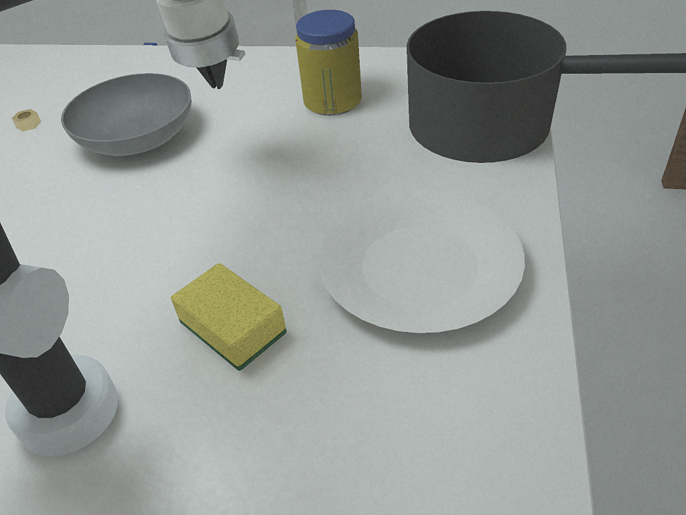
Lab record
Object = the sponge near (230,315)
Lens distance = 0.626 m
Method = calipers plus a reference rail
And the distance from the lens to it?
0.626 m.

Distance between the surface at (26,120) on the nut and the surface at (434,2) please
2.402 m.

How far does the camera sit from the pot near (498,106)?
0.778 m.

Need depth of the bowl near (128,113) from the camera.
0.976 m.

